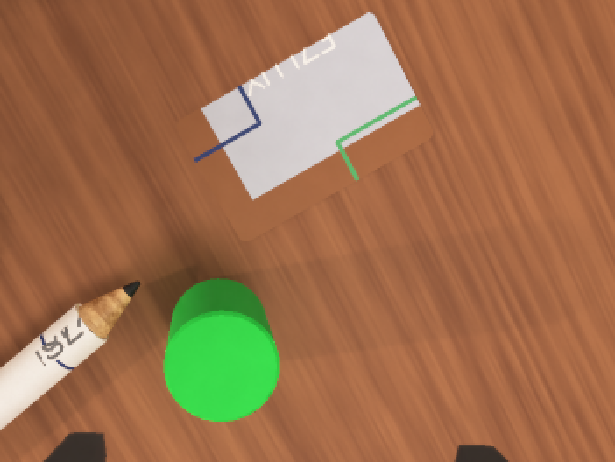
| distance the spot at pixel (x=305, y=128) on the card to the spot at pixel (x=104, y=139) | 3 in |
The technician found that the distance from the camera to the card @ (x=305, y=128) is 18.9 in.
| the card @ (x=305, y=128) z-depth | 18.9 in |
